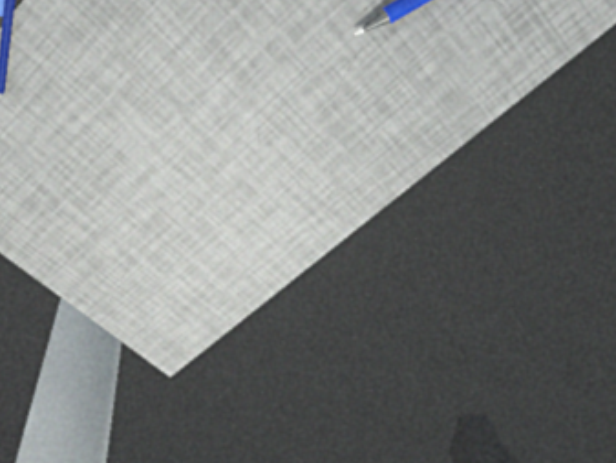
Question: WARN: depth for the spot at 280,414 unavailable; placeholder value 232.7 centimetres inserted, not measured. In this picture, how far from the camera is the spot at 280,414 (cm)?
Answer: 185

